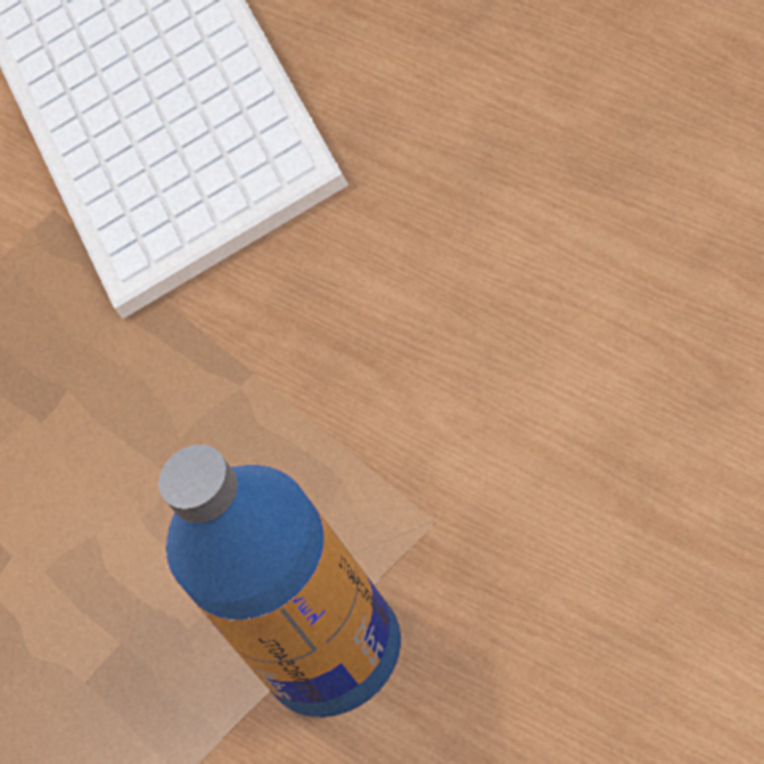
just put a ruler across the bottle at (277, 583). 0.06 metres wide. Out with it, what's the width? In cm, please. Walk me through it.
Physical size = 6.0 cm (as stated)
No estimate is needed, so the answer is 6.0 cm.
